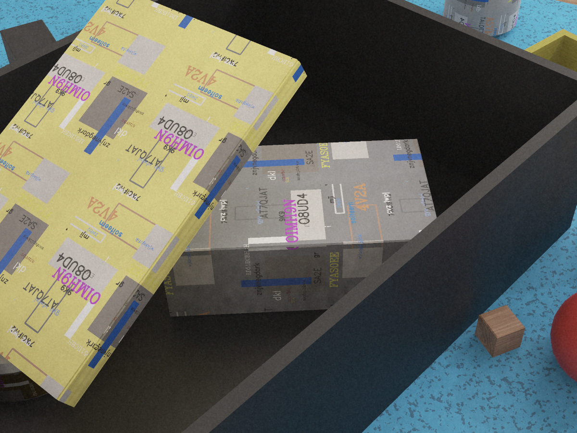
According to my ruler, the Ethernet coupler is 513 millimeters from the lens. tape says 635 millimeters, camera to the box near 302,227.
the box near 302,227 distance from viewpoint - 635 millimeters.
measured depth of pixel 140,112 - 603 millimeters.
